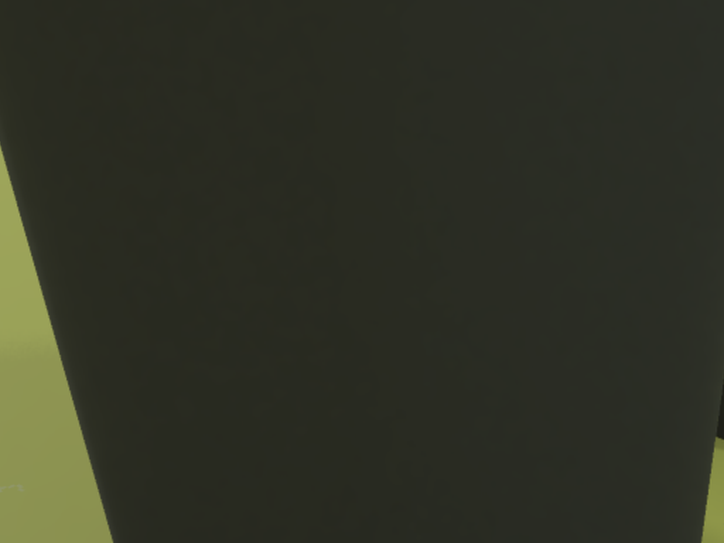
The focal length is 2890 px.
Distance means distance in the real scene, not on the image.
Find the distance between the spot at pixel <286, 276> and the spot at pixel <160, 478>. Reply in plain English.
Roughly 2.8 cm in a straight line.
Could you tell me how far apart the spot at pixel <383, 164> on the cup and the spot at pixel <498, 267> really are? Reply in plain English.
~1.4 cm
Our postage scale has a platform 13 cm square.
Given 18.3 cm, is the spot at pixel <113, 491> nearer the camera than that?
No.
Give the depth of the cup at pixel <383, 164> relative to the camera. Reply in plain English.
Roughly 22.6 cm from the viewpoint.
